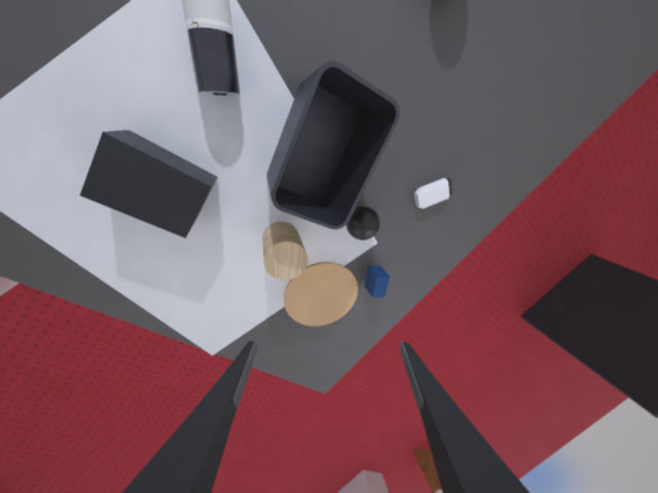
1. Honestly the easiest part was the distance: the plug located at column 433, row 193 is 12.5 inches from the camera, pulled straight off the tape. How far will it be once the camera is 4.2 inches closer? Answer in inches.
8.3 inches.
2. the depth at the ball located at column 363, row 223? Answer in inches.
11.1 inches.
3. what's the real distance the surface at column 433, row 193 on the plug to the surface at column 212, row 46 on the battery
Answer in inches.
10.3 inches.
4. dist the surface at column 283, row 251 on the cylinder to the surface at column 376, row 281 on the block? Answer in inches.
5.6 inches.
